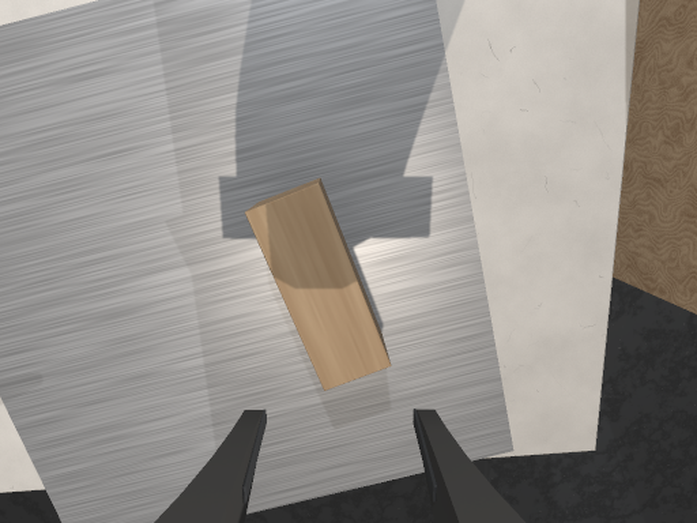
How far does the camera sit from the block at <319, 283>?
9.9 inches.
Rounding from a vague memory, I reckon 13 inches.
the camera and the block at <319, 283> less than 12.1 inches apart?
Yep.
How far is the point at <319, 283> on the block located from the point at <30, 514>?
Just about 55.7 inches.
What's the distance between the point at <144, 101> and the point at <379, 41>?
Roughly 5.8 inches.
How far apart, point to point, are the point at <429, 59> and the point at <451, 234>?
Approximately 4.4 inches.
